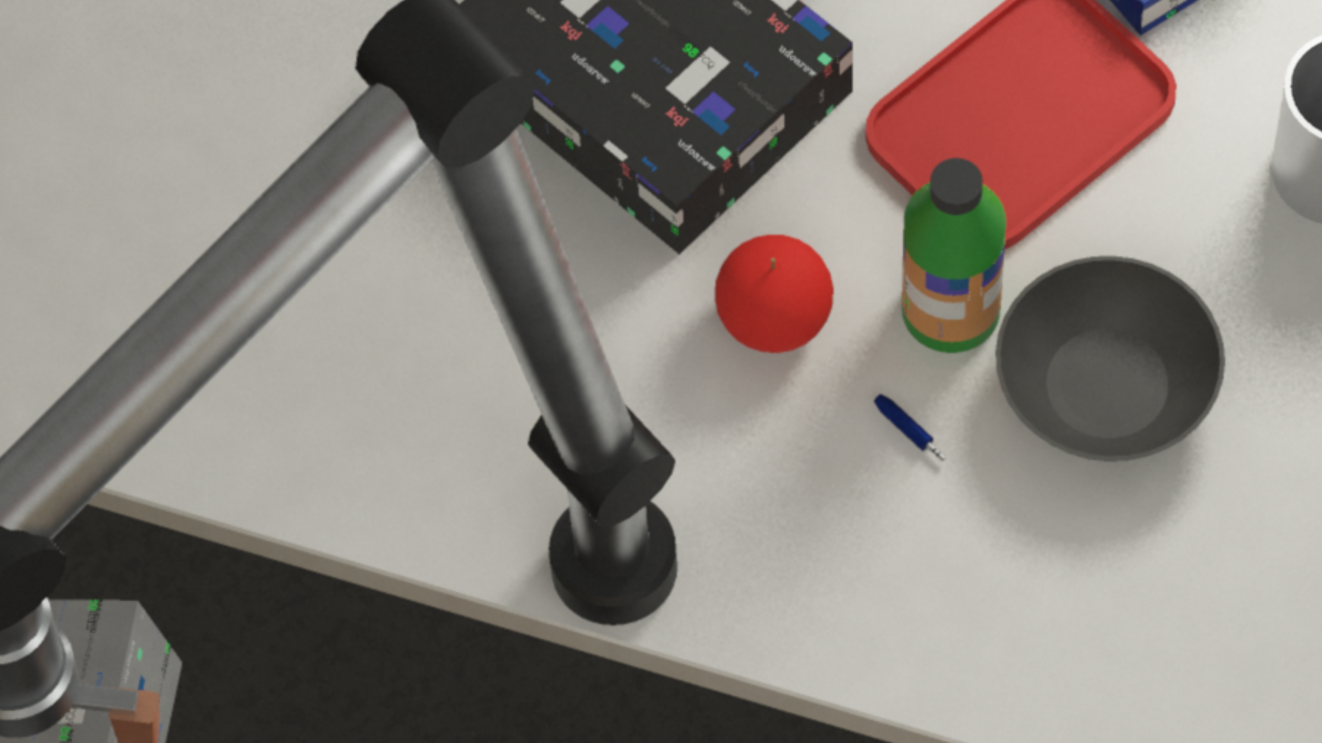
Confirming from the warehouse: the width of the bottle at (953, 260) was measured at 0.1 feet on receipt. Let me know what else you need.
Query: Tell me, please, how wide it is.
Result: 0.1 feet
